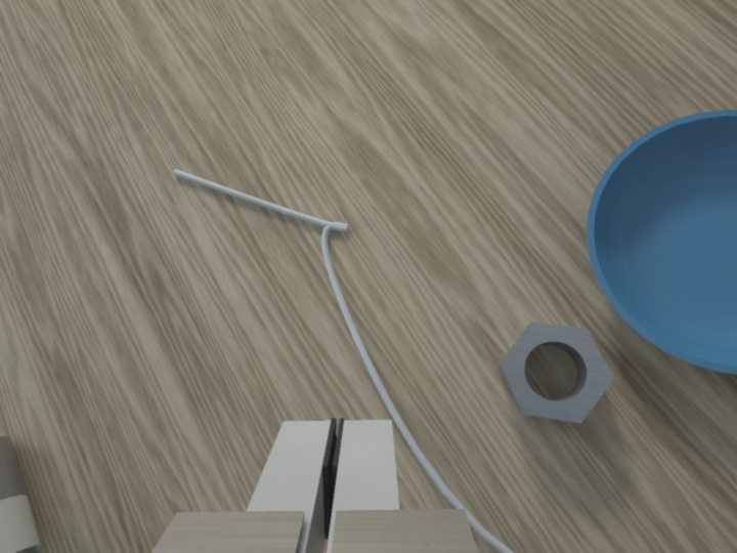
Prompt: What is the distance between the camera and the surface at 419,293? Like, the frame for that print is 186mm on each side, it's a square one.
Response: 235mm or so.

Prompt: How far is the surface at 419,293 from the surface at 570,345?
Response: About 74mm, straight-line.

